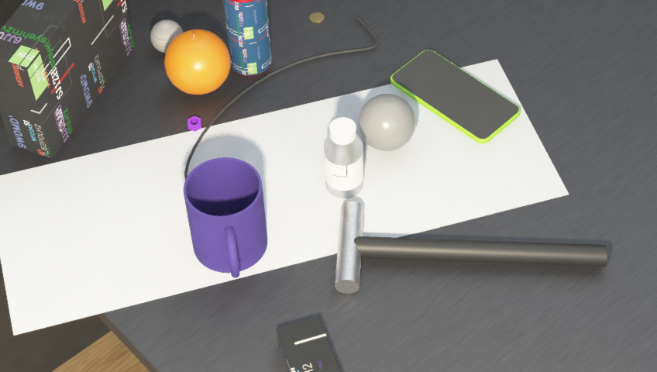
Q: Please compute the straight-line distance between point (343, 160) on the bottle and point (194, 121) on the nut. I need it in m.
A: about 0.23 meters
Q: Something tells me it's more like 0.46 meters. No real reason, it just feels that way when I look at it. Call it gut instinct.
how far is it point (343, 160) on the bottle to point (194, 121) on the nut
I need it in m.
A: about 0.23 meters
